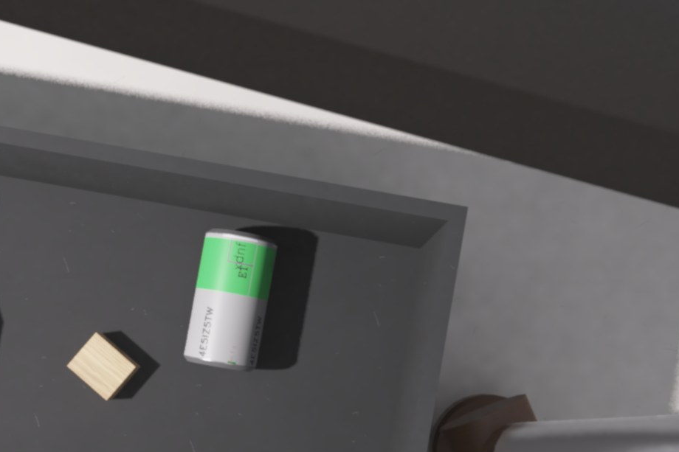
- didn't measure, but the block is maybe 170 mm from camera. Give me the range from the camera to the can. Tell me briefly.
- The can sits about 1000 mm away.
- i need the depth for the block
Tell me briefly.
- Maybe 1036 mm.
